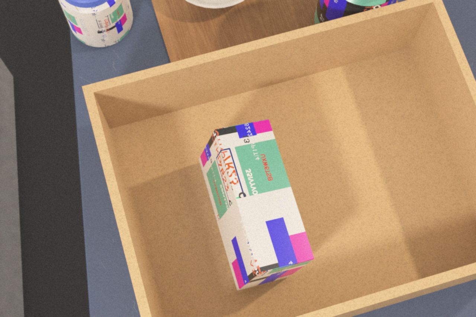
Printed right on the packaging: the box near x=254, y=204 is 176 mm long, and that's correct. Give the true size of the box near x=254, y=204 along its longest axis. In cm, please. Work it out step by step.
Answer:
Physical size ≈ 17.6 cm, as given
Answer: 17.6 cm
